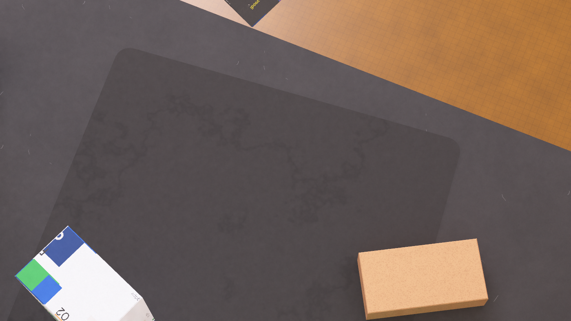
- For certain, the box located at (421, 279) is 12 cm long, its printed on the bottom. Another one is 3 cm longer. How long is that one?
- 15 cm.
